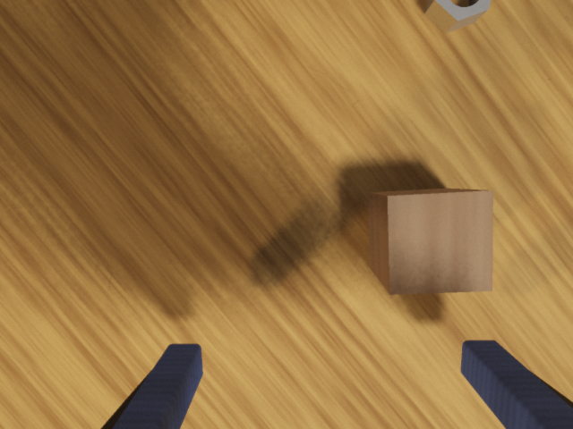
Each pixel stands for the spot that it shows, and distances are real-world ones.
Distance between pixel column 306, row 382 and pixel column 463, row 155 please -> 9.7 cm
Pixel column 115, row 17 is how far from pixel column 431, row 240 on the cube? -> 12.4 cm
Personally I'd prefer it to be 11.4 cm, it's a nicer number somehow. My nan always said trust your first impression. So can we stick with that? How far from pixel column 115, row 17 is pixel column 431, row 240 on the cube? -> 12.4 cm
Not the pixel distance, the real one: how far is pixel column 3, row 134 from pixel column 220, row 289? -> 9.6 cm
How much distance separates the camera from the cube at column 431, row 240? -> 8.5 cm
